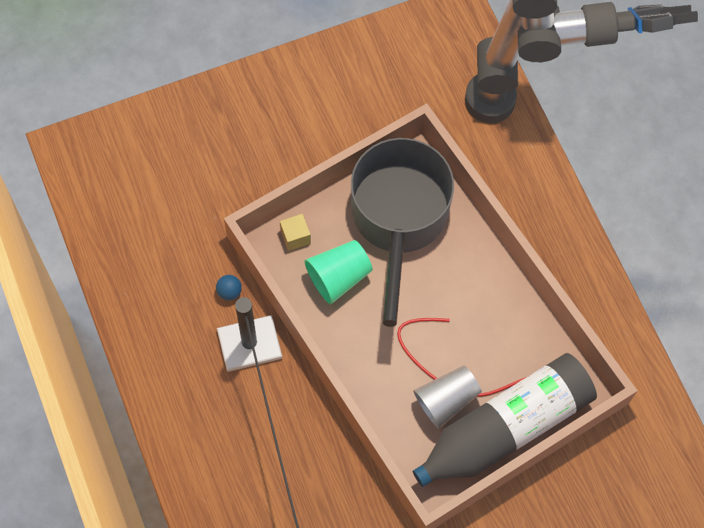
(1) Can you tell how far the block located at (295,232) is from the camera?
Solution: 2.45 m.
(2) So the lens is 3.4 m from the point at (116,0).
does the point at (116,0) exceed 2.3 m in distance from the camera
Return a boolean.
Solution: True
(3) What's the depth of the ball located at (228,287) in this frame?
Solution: 2.23 m.
